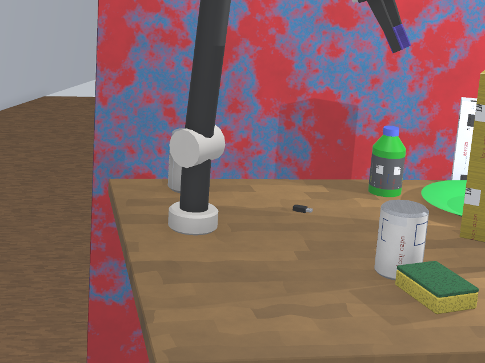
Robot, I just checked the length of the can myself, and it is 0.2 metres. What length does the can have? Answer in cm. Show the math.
Physical size = 20.0 cm (your figure)
There's nothing to calculate: the length is 20.0 cm.
